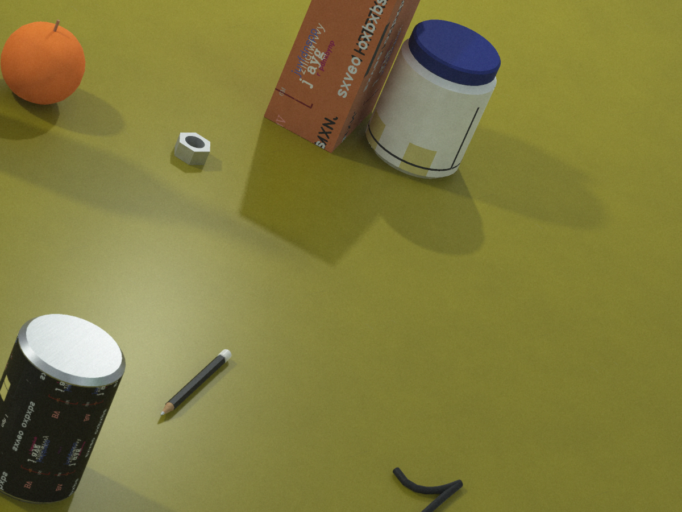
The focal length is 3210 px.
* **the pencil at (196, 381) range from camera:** 231 cm
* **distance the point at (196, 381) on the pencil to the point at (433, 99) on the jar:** 43 cm
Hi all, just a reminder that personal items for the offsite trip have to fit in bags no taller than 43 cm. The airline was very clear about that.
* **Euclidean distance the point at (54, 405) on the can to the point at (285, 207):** 51 cm
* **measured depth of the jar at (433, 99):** 263 cm
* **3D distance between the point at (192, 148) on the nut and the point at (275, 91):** 13 cm
